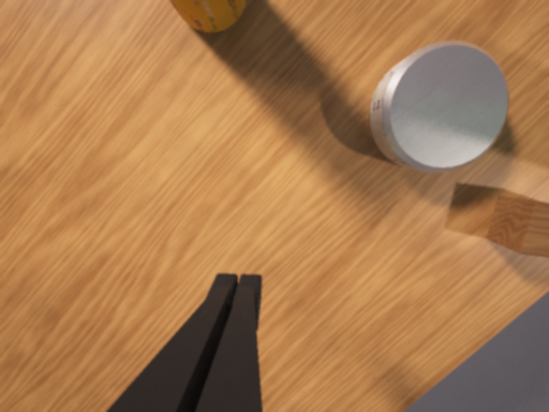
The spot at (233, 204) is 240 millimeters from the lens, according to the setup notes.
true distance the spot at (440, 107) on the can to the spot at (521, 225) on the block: 106 millimeters
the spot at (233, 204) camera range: 240 millimeters
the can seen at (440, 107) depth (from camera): 193 millimeters
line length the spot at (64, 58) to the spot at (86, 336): 228 millimeters
